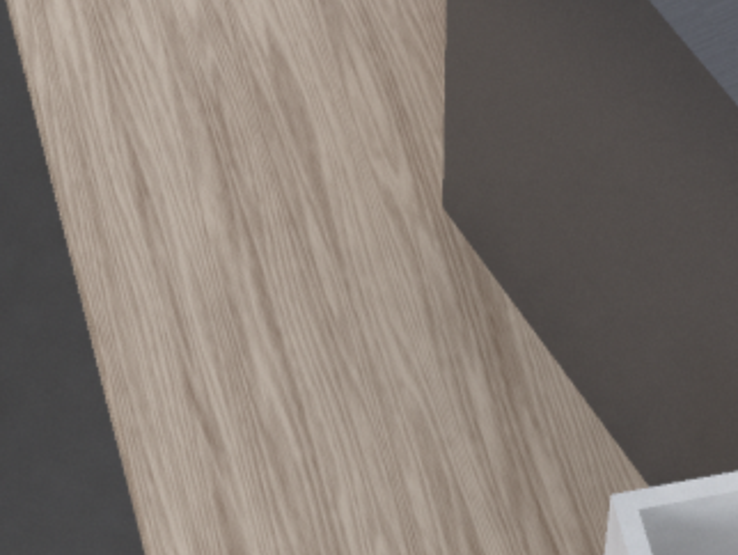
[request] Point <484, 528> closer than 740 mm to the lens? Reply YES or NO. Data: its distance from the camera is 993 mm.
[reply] NO
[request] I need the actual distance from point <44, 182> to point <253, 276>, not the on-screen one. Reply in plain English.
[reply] Straight line: 695 mm.
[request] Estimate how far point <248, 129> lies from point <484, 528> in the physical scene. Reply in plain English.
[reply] Straight line: 201 mm.
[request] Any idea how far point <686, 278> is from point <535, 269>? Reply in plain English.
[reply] I get 126 mm.
